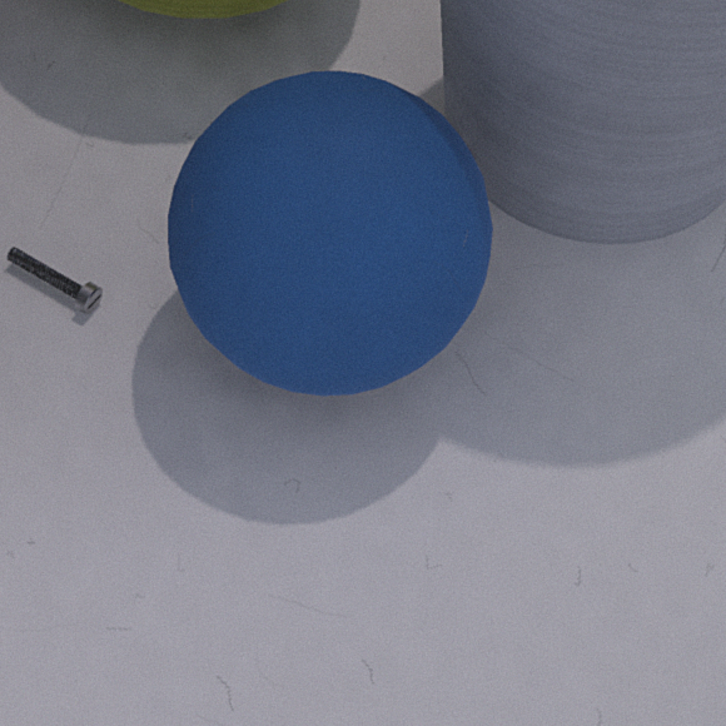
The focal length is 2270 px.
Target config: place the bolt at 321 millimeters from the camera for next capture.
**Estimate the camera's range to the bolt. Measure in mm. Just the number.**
421

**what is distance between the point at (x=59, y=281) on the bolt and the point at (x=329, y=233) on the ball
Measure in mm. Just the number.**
70

